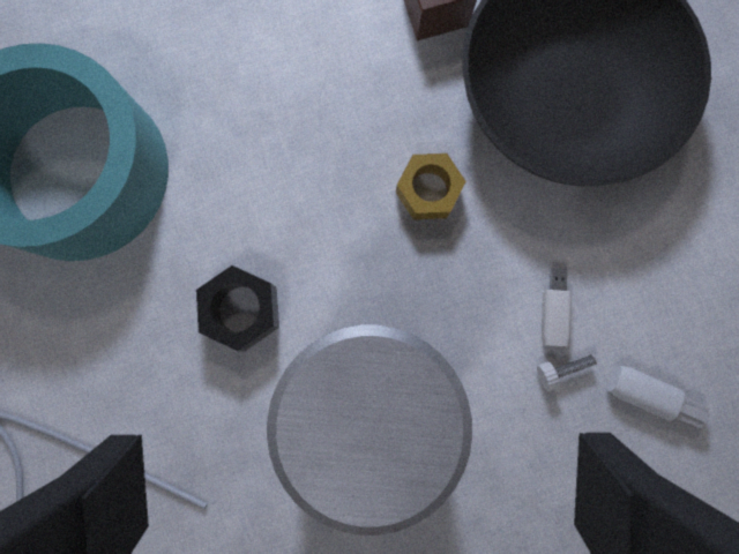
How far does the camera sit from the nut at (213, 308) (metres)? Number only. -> 0.31
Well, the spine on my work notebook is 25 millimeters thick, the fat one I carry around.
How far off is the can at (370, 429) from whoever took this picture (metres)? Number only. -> 0.21
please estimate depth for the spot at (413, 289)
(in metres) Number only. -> 0.326
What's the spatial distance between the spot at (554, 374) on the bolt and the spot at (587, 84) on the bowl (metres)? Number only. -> 0.164
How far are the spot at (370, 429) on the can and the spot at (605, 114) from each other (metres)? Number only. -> 0.233
